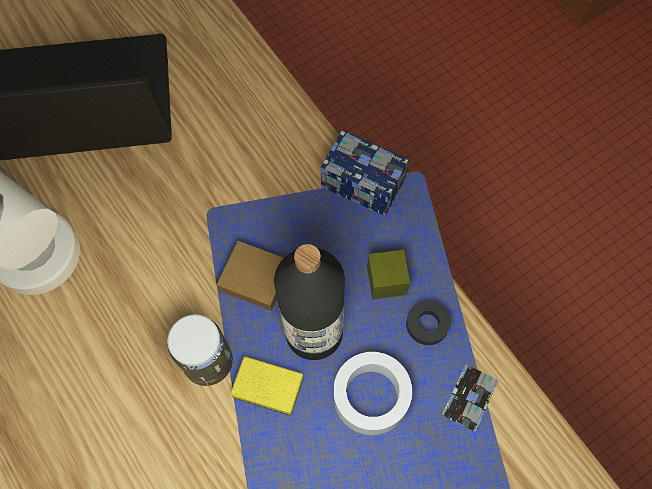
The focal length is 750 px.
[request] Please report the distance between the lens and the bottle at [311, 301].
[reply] Around 35.4 inches.
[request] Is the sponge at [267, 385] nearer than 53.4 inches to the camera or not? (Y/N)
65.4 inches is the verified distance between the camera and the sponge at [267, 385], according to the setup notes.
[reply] N.
